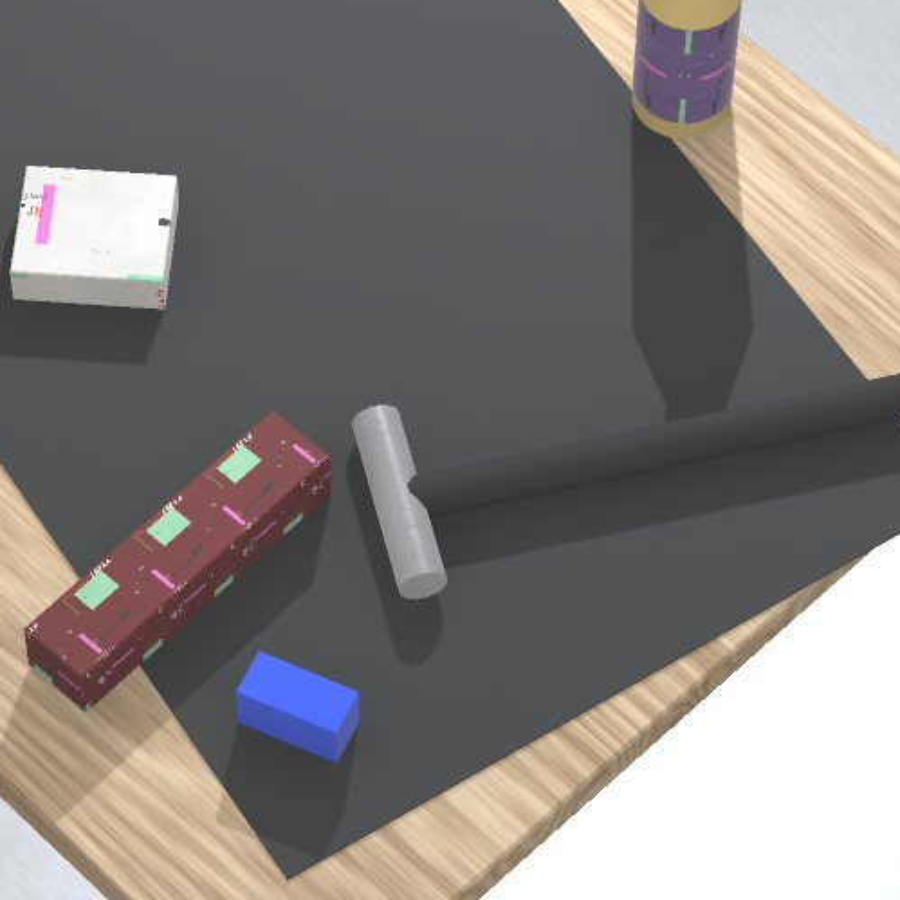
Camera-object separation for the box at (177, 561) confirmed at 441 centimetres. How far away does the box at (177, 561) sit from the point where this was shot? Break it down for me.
Depth ≈ 441.0 cm (your figure)
No estimate is needed, so the answer is 441.0 cm.
